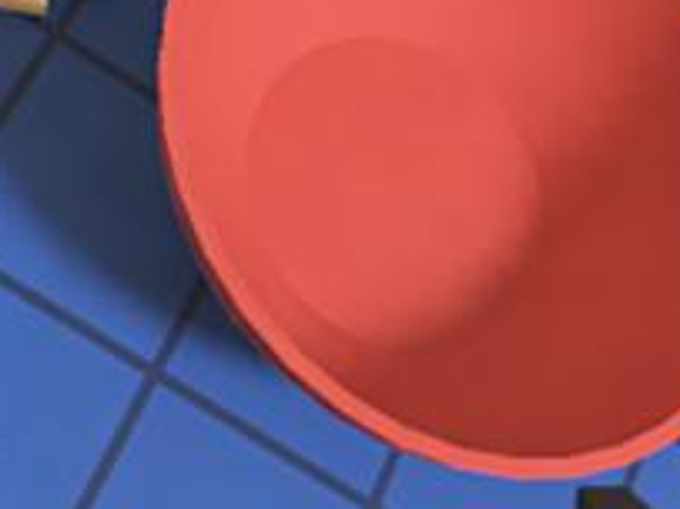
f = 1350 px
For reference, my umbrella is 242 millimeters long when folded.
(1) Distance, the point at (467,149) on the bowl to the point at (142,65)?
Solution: 67 millimeters
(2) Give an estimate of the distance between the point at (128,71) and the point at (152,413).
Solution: 64 millimeters
